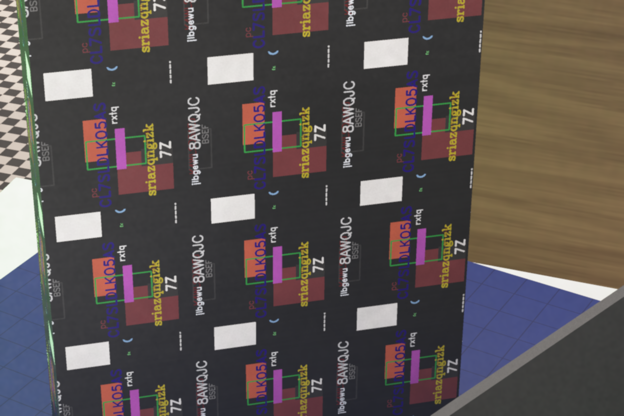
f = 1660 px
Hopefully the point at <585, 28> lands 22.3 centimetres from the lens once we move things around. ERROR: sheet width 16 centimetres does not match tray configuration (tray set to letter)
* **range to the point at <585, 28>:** 121.1 centimetres.
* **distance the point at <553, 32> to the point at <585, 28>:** 2.4 centimetres.
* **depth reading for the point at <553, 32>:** 122.1 centimetres.
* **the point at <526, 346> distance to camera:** 94.8 centimetres.
